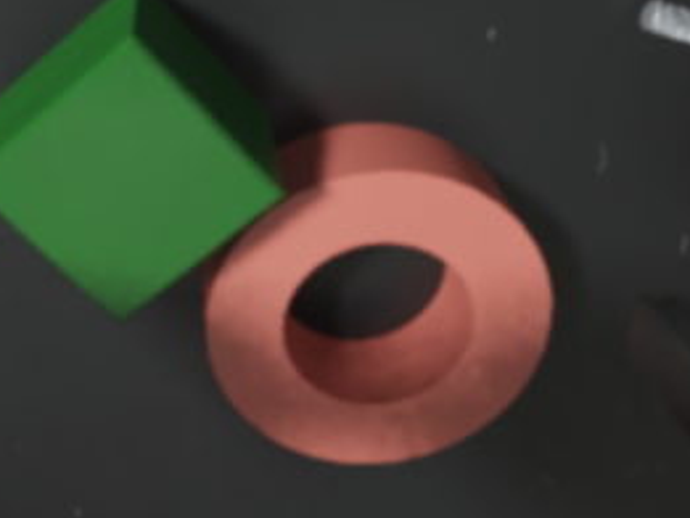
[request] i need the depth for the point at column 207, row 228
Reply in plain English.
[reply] Around 15.5 cm.
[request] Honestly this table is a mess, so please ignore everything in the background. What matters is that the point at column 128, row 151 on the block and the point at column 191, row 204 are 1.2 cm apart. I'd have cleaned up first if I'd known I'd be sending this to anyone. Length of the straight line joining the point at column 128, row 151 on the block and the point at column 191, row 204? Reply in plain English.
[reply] The answer is 1.2 cm.
